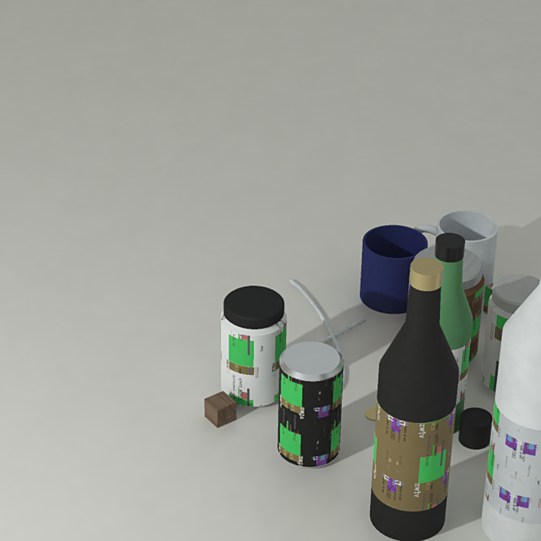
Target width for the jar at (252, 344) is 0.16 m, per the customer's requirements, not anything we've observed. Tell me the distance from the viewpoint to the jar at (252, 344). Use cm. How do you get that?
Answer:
True span ≈ 7.0 cm
Edge pixels: (221, 346), (285, 346)
Span in the image = 285 − 221 = 64 px
Focal length ≈ 1630 px
Depth = focal length × true span / span in the image = 1630 × 7.0 / 64 = 178.3 cm
